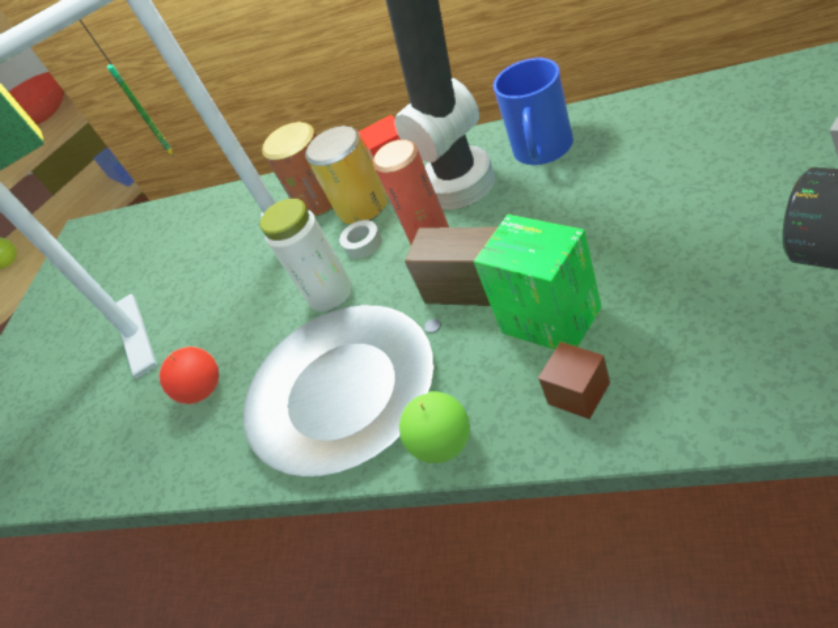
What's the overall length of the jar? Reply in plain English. The overall length of the jar works out to 141 mm.
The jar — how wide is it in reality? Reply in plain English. The width of the jar is 57 mm.
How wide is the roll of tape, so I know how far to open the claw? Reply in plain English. The width of the roll of tape is 46 mm.
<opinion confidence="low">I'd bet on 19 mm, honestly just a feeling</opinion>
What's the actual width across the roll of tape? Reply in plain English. The roll of tape measures 46 mm across.
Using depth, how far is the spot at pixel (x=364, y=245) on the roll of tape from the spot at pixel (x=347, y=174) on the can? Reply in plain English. From the spot at pixel (x=364, y=245) on the roll of tape to the spot at pixel (x=347, y=174) on the can it is 90 mm.
